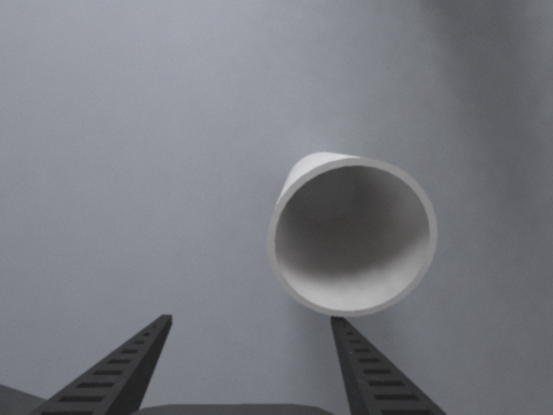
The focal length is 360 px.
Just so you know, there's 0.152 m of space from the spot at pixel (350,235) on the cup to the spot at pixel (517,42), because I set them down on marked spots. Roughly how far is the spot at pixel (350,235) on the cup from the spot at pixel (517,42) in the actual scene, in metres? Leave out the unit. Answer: 0.152
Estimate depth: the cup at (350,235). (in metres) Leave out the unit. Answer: 0.214
